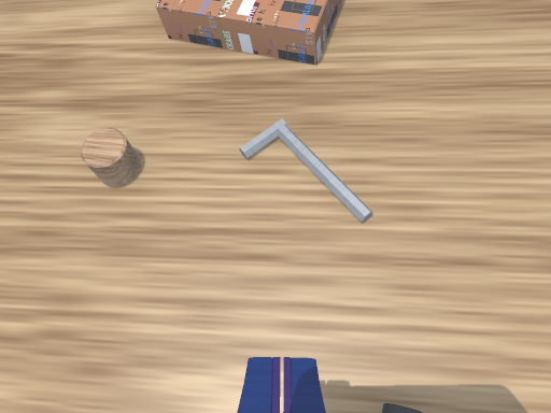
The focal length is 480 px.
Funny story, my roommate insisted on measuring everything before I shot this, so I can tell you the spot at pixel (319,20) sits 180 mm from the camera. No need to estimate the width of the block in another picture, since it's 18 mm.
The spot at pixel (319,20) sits 180 mm from the camera.
